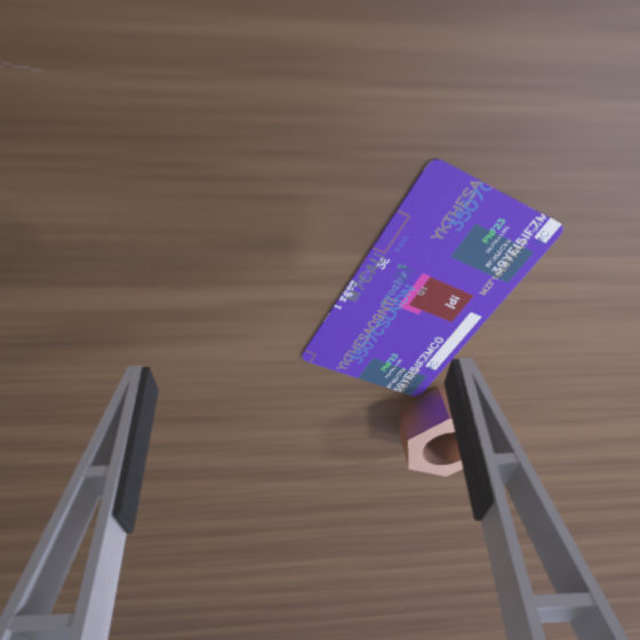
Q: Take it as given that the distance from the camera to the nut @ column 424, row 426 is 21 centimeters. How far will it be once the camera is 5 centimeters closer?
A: 16 centimeters
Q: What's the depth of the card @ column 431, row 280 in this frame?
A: 18 centimeters
